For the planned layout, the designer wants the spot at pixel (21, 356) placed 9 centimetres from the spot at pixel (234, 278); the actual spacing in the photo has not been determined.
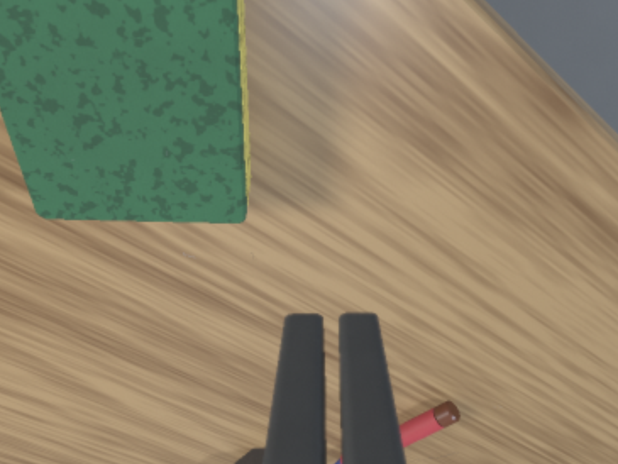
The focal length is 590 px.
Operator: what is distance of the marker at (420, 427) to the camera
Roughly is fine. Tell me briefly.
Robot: The depth at the marker at (420, 427) is 32 centimetres.
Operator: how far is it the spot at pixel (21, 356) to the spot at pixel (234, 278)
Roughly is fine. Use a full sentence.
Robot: Between the spot at pixel (21, 356) and the spot at pixel (234, 278), the distance is 12 centimetres.
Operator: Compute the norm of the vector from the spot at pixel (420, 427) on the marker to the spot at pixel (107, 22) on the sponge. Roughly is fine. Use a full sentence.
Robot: As the crow flies, the spot at pixel (420, 427) on the marker to the spot at pixel (107, 22) on the sponge is 26 centimetres.
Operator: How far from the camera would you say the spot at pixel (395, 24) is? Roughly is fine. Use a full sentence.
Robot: Relative to the camera, the spot at pixel (395, 24) sits at a depth of 19 centimetres.
